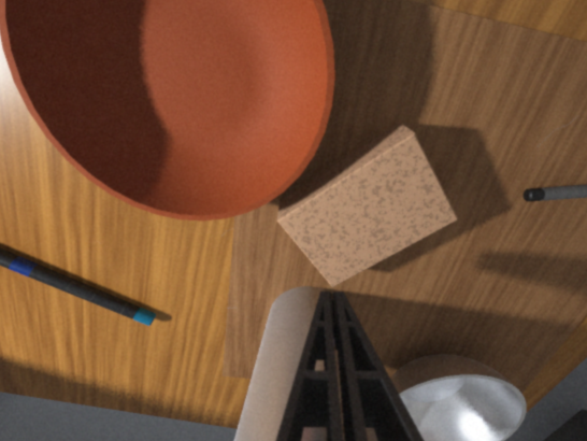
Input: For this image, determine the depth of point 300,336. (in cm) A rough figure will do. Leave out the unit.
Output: 17
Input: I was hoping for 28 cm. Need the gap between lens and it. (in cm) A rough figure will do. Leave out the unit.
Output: 17
